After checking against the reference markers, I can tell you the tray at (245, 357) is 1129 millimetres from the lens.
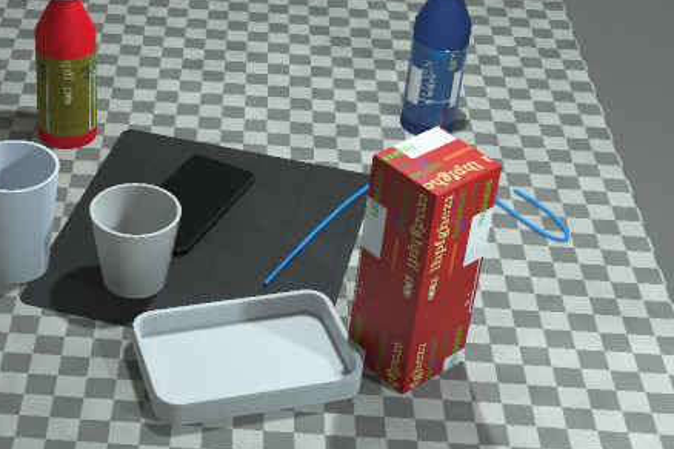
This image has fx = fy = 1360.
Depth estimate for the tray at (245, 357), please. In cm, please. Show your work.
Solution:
Depth = 112.9 cm (as stated)
There's nothing to calculate: the depth is 112.9 cm.
